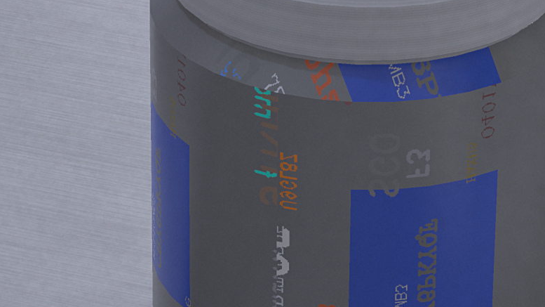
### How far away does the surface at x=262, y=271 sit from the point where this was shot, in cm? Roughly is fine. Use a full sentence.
The depth of the surface at x=262, y=271 is 71 centimetres.

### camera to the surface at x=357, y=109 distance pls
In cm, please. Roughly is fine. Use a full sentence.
Relative to the camera, the surface at x=357, y=109 sits at a depth of 69 centimetres.

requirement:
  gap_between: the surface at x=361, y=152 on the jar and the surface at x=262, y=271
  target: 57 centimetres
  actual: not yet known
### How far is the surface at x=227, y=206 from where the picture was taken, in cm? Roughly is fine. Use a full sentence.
The camera is separated from the surface at x=227, y=206 by 71 centimetres.

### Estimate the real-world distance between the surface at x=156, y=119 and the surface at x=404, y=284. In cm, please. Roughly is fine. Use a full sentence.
The Euclidean distance from the surface at x=156, y=119 to the surface at x=404, y=284 measures 6 centimetres.

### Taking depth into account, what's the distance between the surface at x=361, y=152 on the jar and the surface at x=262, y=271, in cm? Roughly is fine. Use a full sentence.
The straight-line distance between the surface at x=361, y=152 on the jar and the surface at x=262, y=271 is 3 centimetres.

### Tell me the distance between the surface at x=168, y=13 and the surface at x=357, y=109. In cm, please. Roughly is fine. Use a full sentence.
The segment joining the surface at x=168, y=13 and the surface at x=357, y=109 has a length of 5 centimetres.

